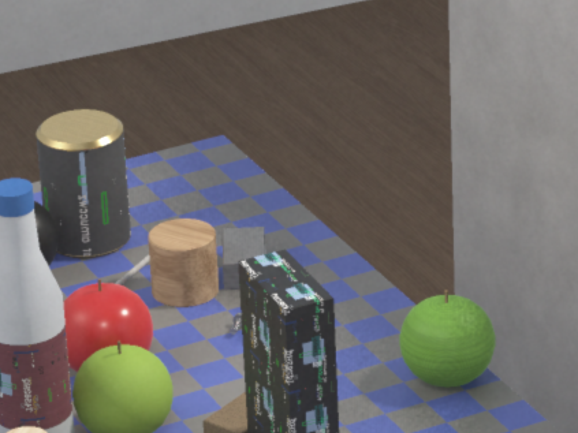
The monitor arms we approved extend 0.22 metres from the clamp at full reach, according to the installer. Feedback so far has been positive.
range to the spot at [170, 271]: 2.6 metres
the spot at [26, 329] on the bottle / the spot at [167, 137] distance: 2.33 metres
